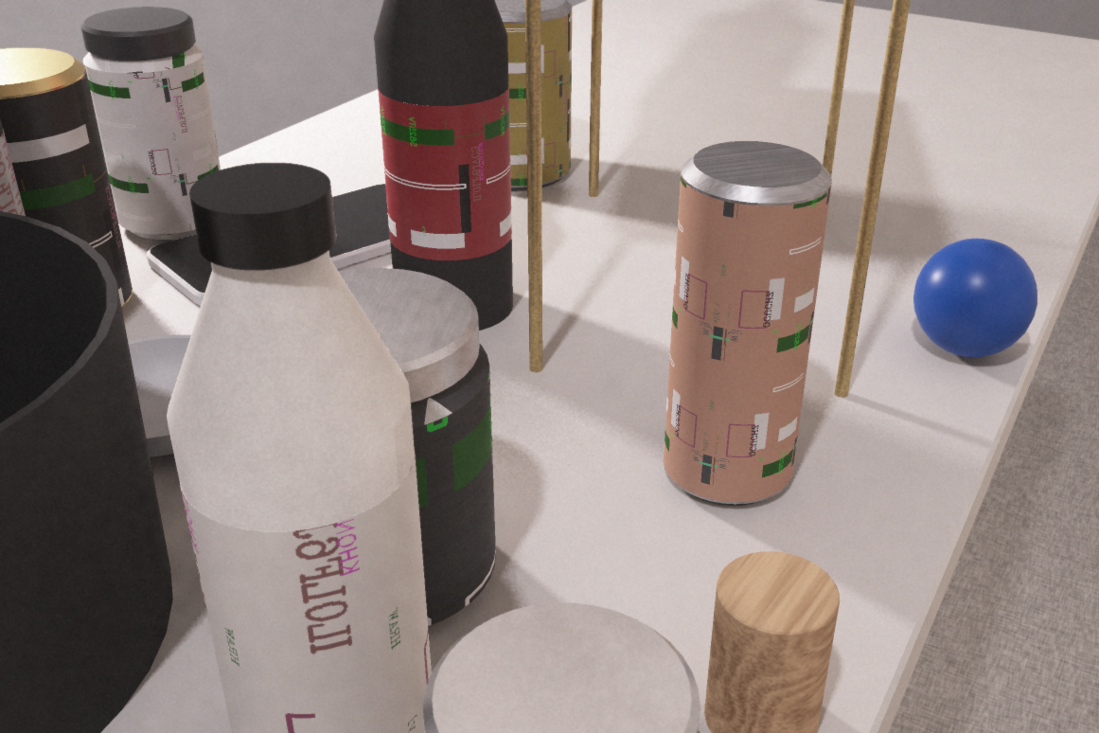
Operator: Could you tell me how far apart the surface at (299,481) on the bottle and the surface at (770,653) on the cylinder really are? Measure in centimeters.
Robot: From the surface at (299,481) on the bottle to the surface at (770,653) on the cylinder it is 14.3 cm.
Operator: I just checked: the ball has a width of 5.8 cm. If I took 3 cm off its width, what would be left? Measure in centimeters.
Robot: Going by the figure you gave, it's 2.8 cm.
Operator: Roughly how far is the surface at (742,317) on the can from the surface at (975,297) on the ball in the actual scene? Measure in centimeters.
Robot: The vector from the surface at (742,317) on the can to the surface at (975,297) on the ball has a length of 17.9 cm.
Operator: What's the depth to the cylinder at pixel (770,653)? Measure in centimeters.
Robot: In camera coordinates, the cylinder at pixel (770,653) has a depth of 34.6 cm.
